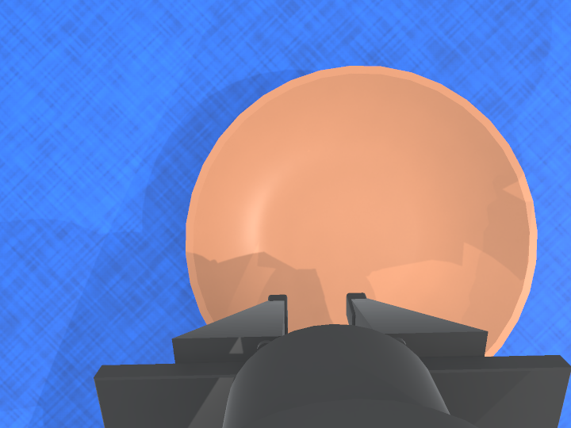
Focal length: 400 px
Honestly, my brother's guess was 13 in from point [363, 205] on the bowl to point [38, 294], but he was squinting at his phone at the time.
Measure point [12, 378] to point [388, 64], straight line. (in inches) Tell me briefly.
The distance is about 8.9 in.
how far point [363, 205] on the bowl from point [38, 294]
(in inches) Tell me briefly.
That's roughly 6.1 in.
